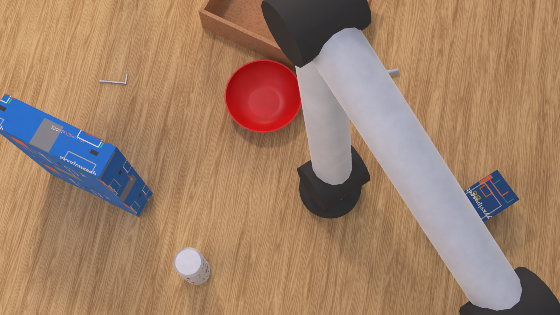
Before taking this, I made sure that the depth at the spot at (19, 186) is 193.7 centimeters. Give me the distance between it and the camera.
193.7 centimeters.

